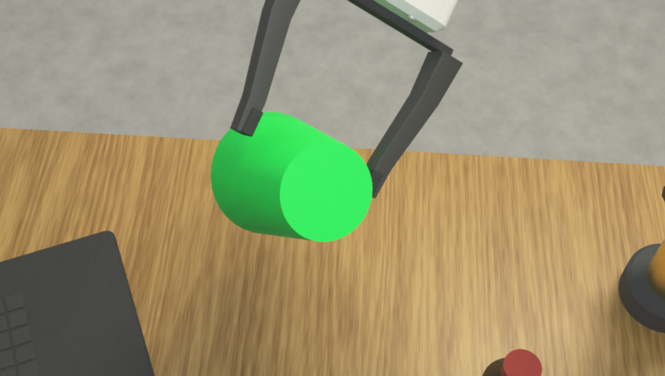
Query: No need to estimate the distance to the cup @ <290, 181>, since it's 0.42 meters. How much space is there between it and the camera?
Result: It's 0.42 meters, as stated.
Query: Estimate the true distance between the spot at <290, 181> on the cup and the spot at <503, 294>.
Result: 0.351 meters
